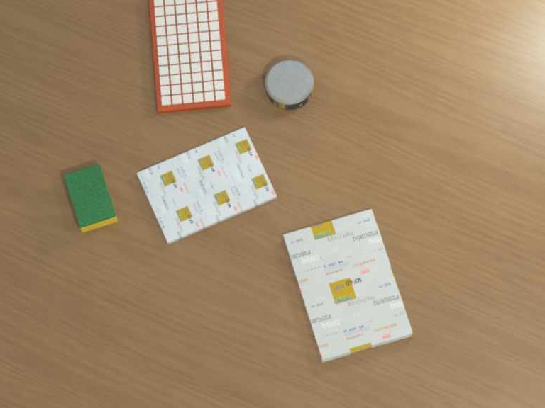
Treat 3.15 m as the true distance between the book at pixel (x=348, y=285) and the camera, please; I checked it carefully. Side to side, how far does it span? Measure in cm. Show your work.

Distance = 315.0 cm (as stated)
Edges: (303, 299), (392, 271)
Size in pixels = sqrt((392 - 303)**2 + (299 - 271)**2) = 93 px
Focal length ~ 2460 px
Real size = distance * size in pixels / focal length = 315.0 * 93 / 2460 = 11.9 cm
